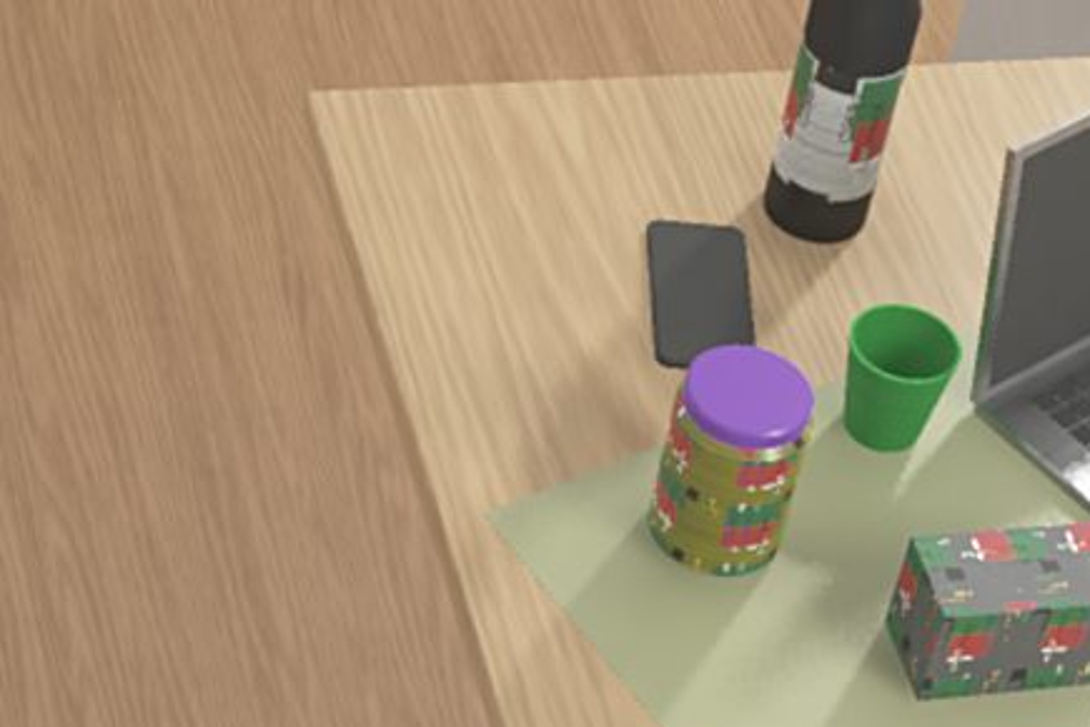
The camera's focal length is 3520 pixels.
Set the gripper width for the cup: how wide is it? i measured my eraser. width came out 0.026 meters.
0.07 meters

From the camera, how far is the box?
About 2.16 meters.

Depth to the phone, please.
2.42 meters.

